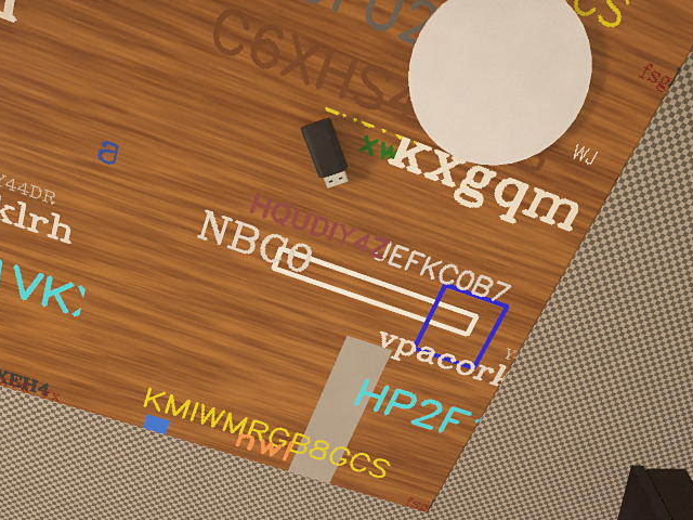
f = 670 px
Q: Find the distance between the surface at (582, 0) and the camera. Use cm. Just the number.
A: 32
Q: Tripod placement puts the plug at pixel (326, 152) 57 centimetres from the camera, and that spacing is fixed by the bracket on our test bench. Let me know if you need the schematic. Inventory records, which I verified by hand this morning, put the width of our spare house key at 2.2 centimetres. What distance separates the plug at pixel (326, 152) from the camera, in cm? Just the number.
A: 57
